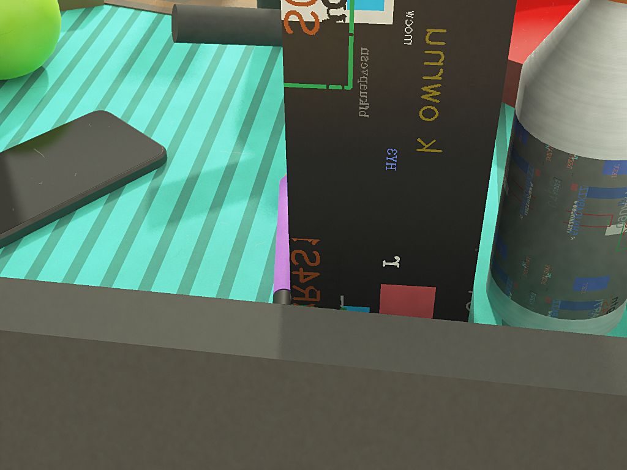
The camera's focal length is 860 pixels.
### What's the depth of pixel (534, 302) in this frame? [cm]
37.5 cm.

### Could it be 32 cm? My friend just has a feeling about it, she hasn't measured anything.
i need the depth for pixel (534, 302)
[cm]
37.5 cm.

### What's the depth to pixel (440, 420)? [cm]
22.4 cm.

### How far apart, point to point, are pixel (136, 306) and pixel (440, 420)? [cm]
8.7 cm.

